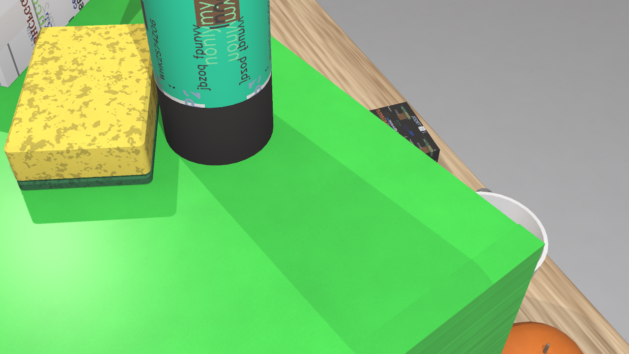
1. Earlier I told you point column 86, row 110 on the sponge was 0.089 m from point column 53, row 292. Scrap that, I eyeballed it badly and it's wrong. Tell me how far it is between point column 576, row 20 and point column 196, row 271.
approx. 2.211 m
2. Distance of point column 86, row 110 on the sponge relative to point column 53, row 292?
approx. 0.095 m
